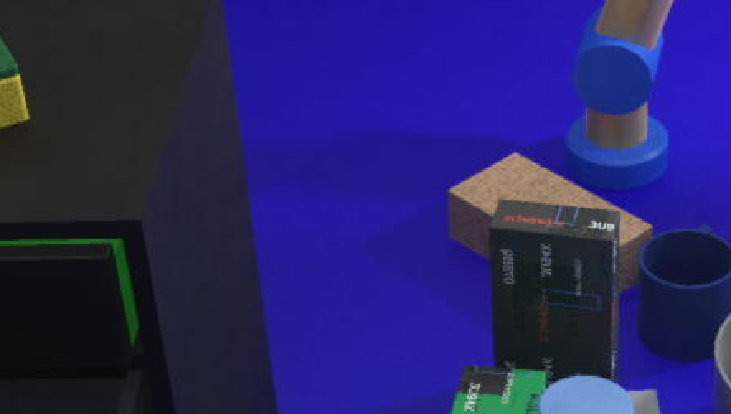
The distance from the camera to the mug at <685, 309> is 53.1 inches.
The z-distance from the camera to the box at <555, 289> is 49.9 inches.
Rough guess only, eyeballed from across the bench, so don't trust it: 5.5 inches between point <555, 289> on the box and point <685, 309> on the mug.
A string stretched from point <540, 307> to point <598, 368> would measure 2.8 inches.
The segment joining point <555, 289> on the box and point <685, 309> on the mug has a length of 5.6 inches.
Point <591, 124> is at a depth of 62.5 inches.
